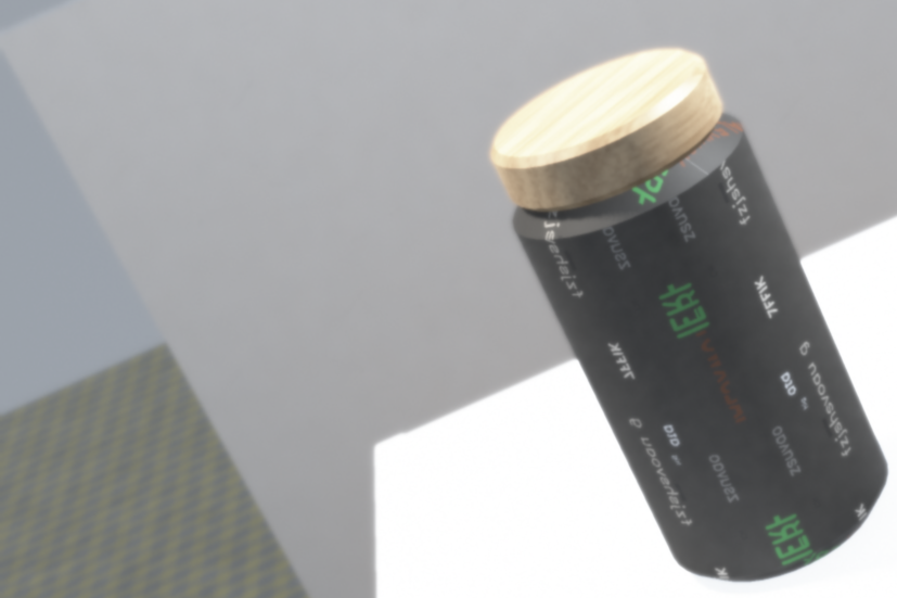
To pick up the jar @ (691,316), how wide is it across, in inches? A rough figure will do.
Roughly 2 inches
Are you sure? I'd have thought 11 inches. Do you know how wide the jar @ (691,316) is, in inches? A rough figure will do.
Roughly 2 inches
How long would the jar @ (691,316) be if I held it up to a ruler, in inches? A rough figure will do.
Roughly 5 inches
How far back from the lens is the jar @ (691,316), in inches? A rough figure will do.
Roughly 22 inches
